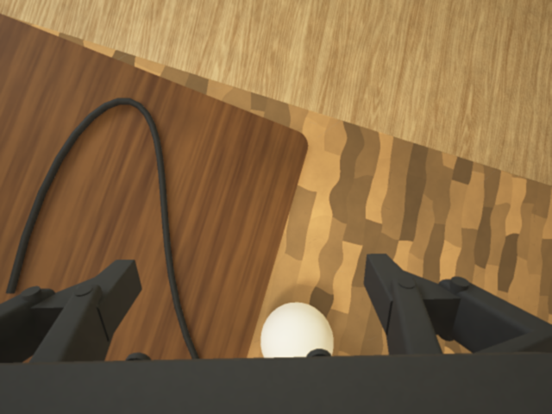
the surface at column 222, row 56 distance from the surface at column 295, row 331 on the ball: 112 centimetres
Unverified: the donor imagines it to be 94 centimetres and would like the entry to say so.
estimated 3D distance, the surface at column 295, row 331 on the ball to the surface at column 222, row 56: 112 centimetres
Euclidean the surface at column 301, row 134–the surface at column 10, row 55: 27 centimetres
